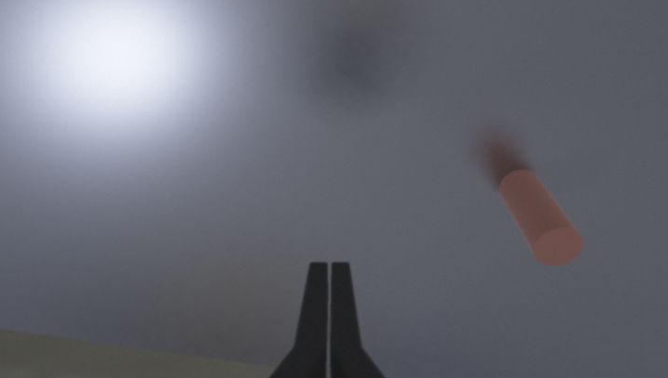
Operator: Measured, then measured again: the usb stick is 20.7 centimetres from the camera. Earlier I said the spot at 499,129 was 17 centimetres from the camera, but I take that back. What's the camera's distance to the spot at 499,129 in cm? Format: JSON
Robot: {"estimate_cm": 18.7}
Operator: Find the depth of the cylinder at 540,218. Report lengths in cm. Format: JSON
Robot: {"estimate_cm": 16.6}
